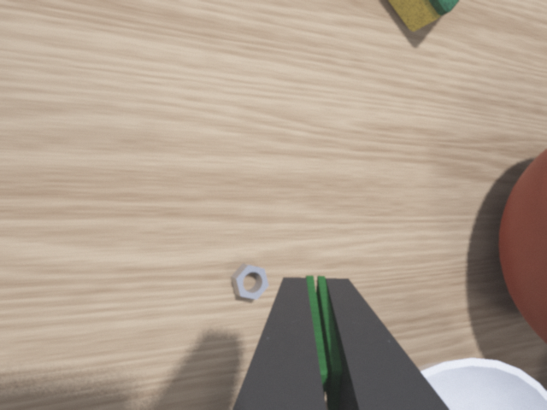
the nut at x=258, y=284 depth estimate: 0.172 meters
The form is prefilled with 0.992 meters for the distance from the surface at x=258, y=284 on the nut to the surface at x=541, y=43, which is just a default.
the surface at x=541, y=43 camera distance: 0.26 meters
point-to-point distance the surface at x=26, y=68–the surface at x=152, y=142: 0.047 meters
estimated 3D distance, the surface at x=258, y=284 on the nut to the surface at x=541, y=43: 0.238 meters
